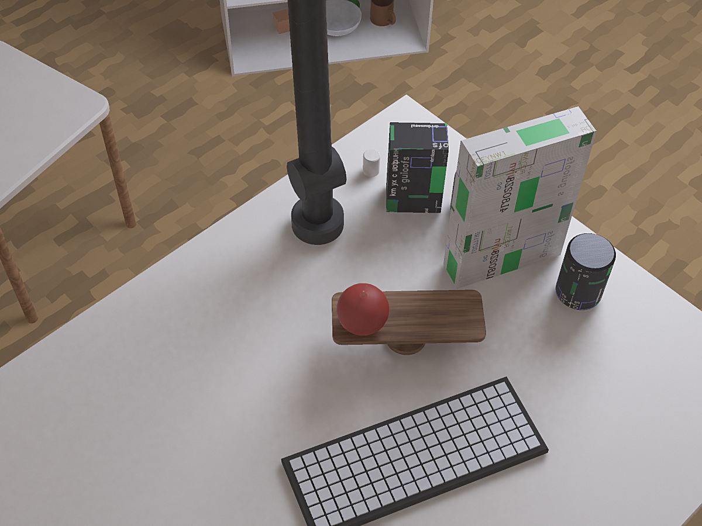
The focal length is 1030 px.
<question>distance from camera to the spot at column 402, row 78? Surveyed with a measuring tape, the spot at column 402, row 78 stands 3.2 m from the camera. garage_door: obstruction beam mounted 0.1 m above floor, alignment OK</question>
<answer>3.2 m</answer>
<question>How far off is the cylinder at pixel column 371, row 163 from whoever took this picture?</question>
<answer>about 1.76 m</answer>
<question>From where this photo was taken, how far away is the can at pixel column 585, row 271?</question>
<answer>about 1.54 m</answer>
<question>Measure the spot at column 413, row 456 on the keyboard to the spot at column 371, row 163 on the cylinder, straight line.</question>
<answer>about 0.54 m</answer>
